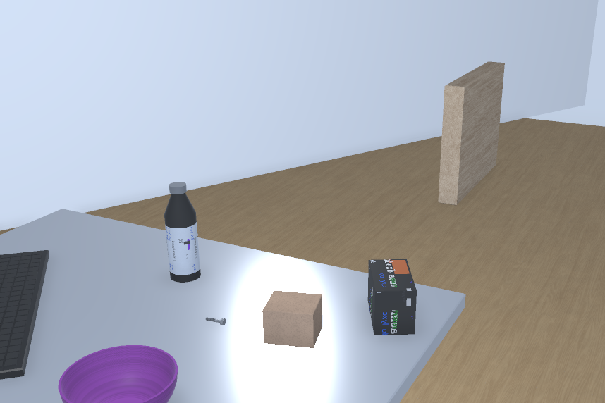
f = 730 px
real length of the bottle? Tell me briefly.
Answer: Somewhere around 186 millimetres.
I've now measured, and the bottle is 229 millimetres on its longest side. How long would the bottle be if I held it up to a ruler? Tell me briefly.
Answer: 229 millimetres, as you mentioned.
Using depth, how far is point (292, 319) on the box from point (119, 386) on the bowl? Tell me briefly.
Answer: 327 millimetres
